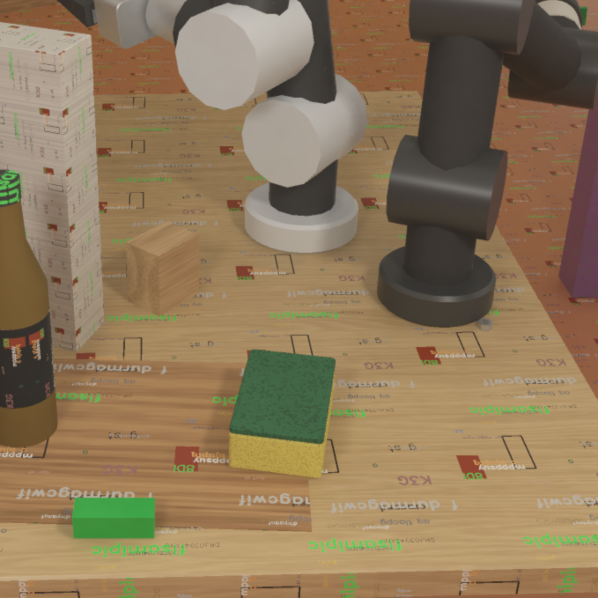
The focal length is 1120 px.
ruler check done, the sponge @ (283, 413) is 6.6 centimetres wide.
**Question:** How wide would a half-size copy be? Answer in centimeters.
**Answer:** That comes to 3.3 centimetres.

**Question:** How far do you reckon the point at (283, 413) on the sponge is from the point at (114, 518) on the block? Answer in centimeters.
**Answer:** 14.4 centimetres

